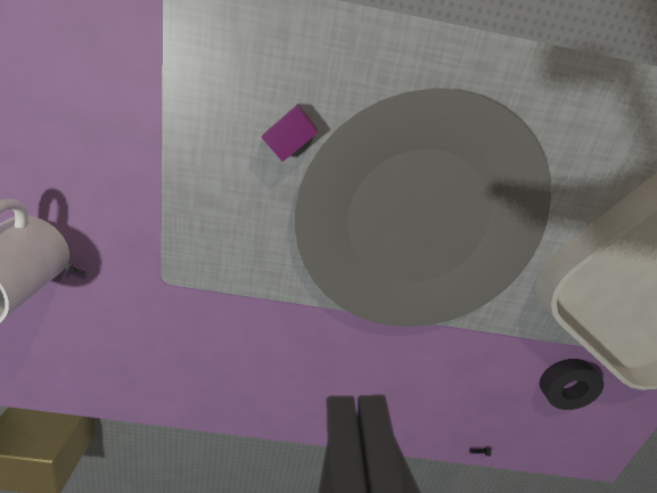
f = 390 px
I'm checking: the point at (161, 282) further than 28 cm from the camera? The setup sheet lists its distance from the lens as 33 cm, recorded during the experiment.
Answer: yep
